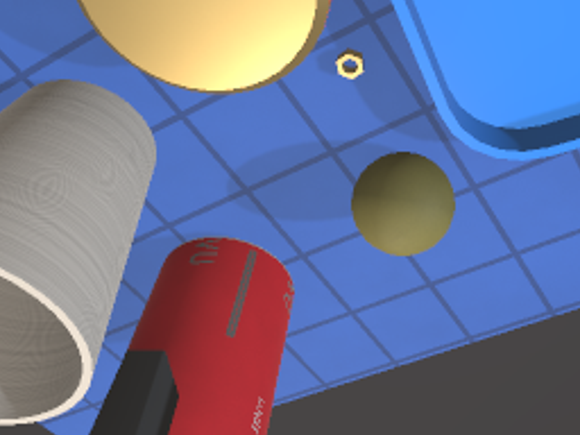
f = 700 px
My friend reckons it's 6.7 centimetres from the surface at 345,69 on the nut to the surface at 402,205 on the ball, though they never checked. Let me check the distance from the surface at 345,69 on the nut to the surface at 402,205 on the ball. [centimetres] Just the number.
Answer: 5.7
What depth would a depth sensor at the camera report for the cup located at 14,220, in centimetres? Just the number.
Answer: 22.4
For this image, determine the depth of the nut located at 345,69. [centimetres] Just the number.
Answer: 27
